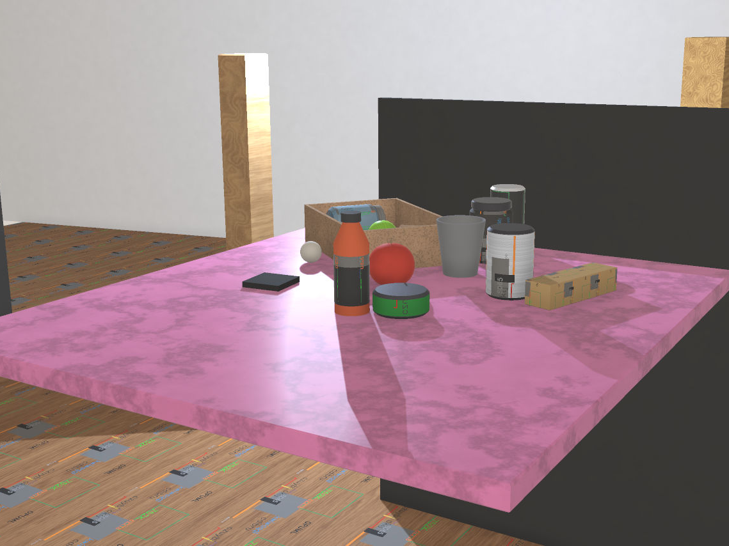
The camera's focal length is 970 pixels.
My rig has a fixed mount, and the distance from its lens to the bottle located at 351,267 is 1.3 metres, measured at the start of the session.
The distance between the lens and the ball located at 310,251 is 1.61 metres.
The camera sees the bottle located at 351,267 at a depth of 1.3 metres.
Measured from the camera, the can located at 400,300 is 1.29 metres away.
